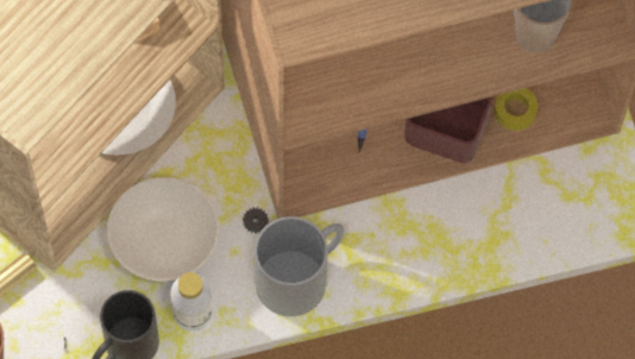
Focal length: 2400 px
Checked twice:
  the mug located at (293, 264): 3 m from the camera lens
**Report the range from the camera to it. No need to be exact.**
3 m

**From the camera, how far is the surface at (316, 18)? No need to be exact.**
2.6 m

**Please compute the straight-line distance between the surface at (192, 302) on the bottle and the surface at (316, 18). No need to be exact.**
0.4 m

